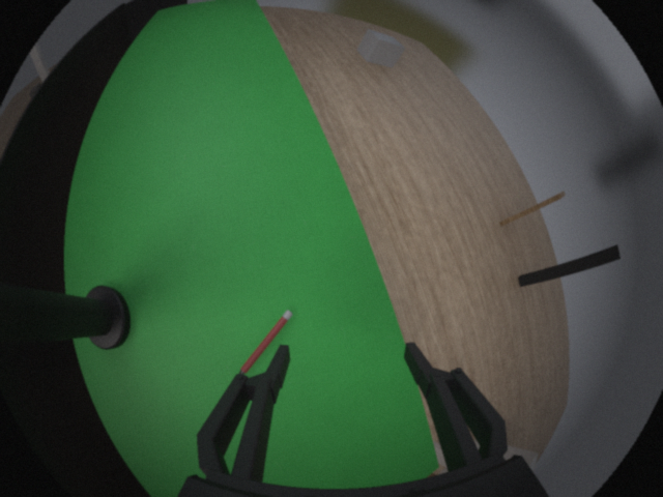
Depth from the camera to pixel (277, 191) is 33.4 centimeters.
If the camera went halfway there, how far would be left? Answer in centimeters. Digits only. 16.7
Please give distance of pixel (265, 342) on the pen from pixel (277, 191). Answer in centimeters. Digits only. 22.2
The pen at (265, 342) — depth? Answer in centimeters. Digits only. 26
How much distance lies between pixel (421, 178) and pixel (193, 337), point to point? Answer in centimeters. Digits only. 175.6
